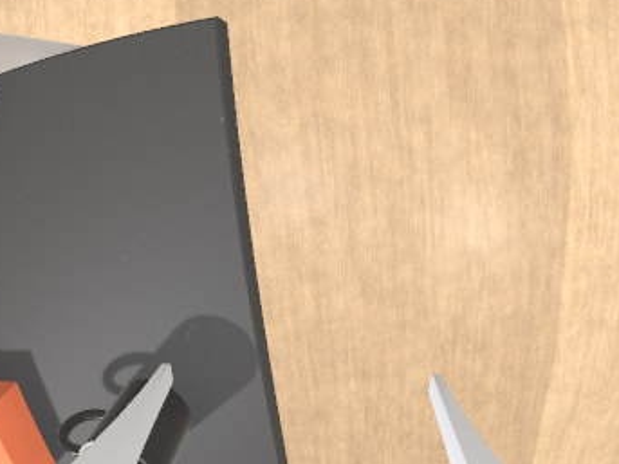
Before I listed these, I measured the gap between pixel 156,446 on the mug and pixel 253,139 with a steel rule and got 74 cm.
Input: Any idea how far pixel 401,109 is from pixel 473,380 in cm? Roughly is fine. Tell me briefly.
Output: The straight-line distance between pixel 401,109 and pixel 473,380 is 67 cm.
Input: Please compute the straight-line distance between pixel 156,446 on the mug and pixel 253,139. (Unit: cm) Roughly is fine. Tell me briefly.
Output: Going straight from pixel 156,446 on the mug to pixel 253,139 covers 74 cm.
